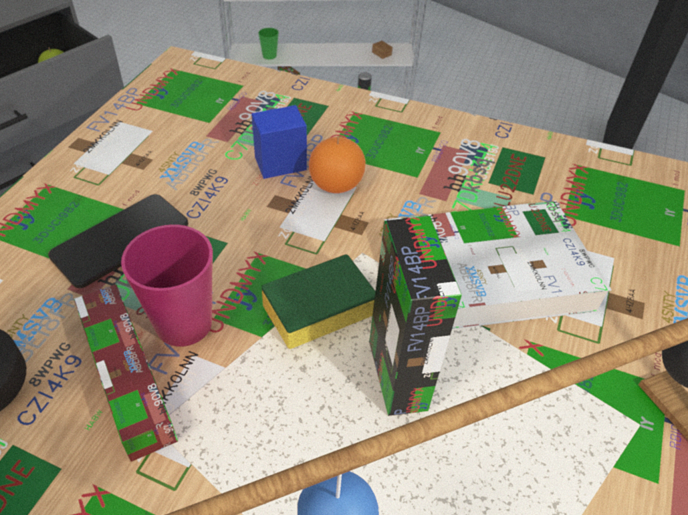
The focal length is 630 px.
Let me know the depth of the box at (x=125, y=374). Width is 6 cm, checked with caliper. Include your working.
Physical size ≈ 6.0 cm (from the question)
Edge pixels: (101, 380), (148, 363)
Size in the image = √((148 - 101)² + (380 - 363)²) = 50 px
Distance = focal length × physical size / size in the image = 630 × 6.0 / 50 = 75.6 cm
